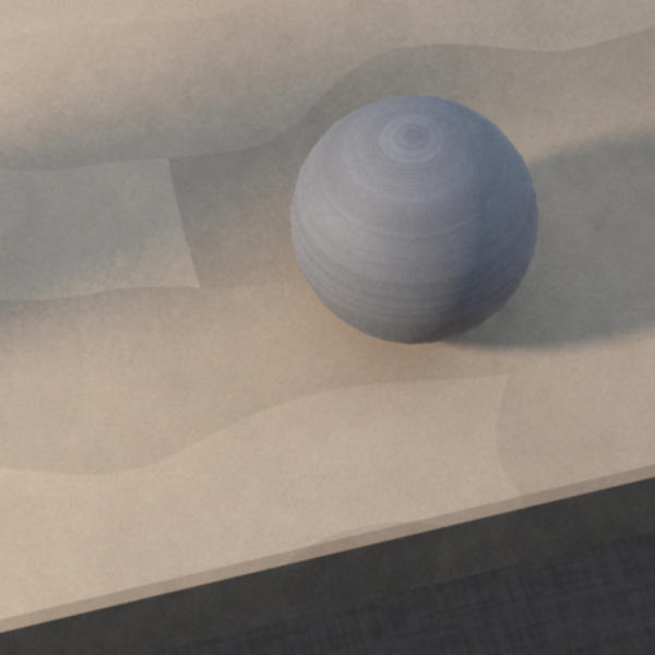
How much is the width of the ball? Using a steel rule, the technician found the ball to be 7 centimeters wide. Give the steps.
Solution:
Actual size = 7.0 cm (from the question)
So the width is 7.0 cm.
